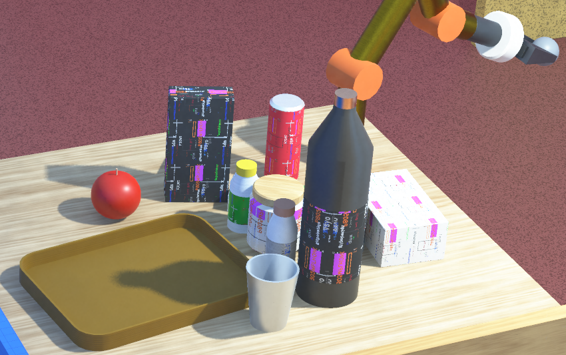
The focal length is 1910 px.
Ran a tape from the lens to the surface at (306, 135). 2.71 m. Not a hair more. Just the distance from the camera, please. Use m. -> 2.71 m
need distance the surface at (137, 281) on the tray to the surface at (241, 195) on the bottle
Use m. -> approx. 0.19 m
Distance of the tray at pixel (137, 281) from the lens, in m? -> approx. 2.35 m
